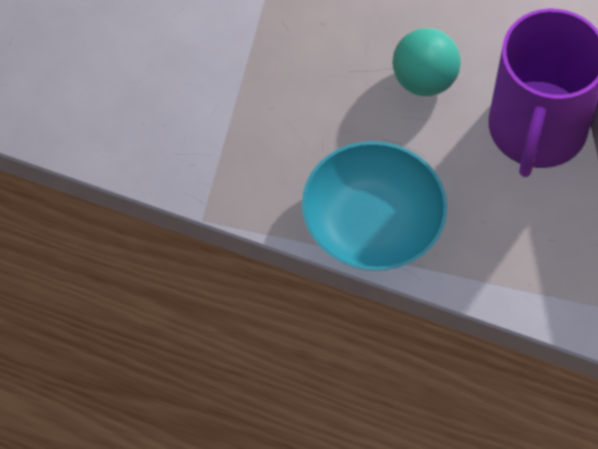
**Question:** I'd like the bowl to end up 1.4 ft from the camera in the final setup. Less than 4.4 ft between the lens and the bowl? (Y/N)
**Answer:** N

